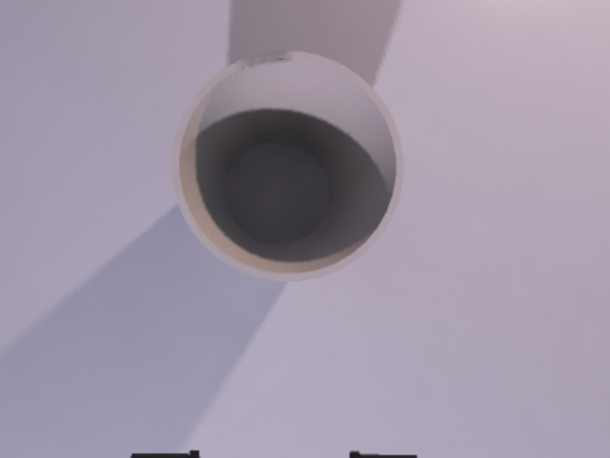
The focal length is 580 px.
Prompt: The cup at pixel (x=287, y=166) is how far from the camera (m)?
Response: 0.31 m.

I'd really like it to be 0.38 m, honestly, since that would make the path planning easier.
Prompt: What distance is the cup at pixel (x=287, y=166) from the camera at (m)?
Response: 0.31 m.

